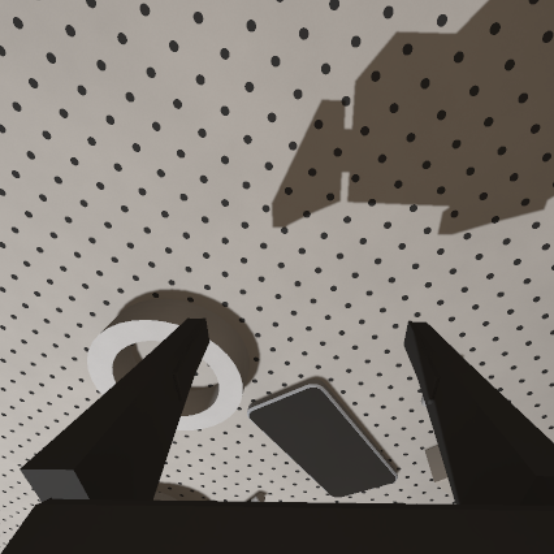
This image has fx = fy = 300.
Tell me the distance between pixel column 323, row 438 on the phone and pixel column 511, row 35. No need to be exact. 30 centimetres
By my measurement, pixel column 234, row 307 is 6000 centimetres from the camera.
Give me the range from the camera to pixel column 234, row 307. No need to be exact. That 6000 centimetres doesn't fit this picture. I'd estimate 22 centimetres.
